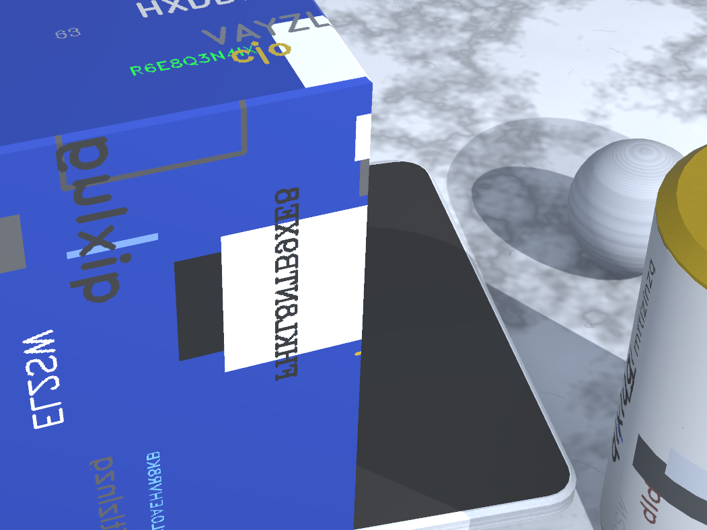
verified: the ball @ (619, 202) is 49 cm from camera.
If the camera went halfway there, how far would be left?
24.5 cm
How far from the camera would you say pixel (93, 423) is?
25.4 cm
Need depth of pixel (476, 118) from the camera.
58.2 cm
